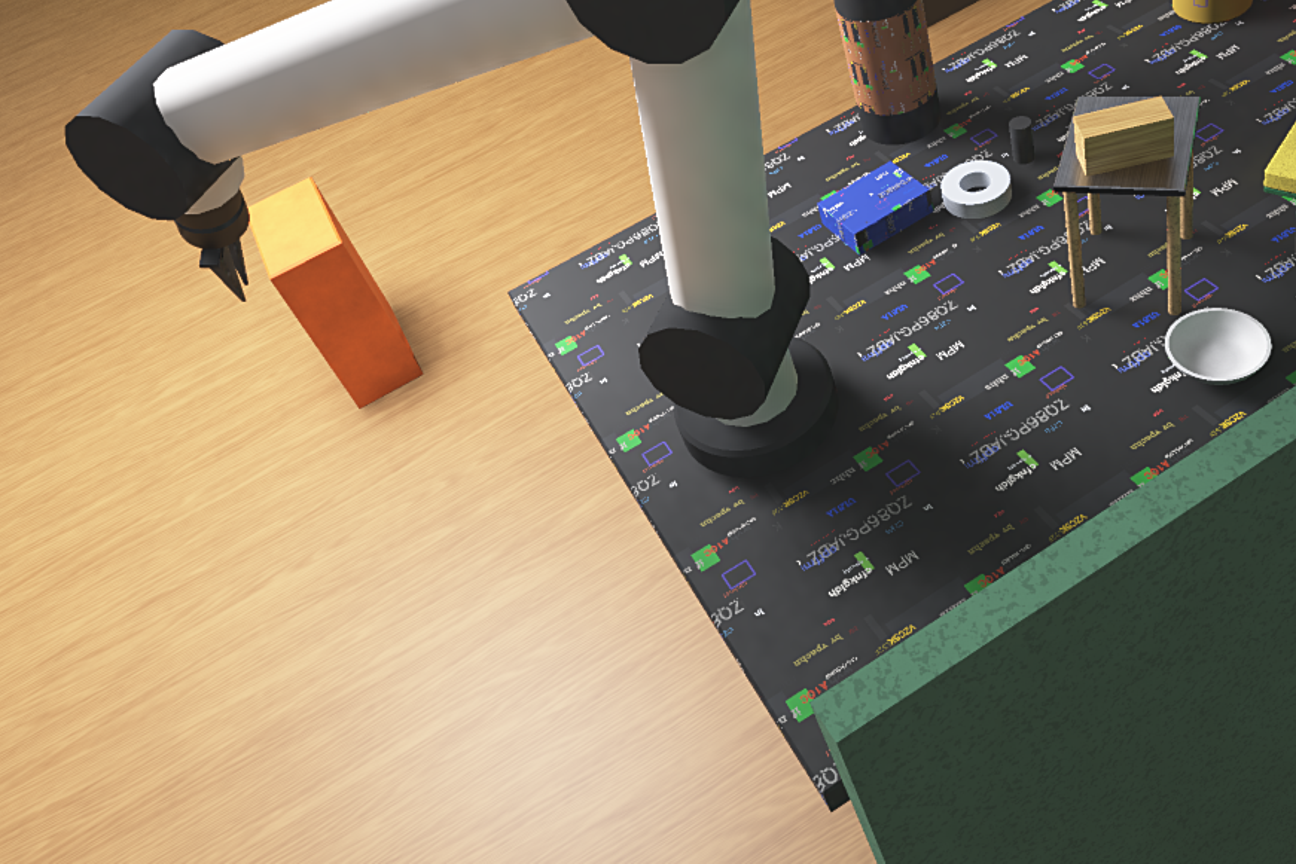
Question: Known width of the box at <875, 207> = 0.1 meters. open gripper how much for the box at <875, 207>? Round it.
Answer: 0.1 meters

